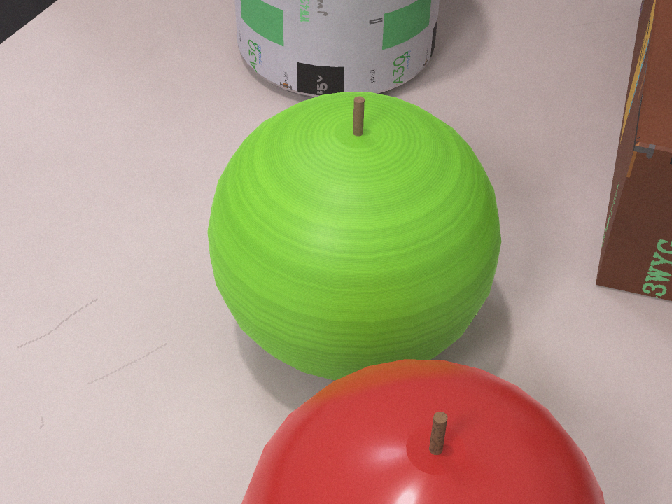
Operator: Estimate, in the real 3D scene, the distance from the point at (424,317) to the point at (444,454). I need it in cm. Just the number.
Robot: 6.3
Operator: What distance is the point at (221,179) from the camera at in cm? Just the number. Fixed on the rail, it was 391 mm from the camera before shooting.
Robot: 39.1
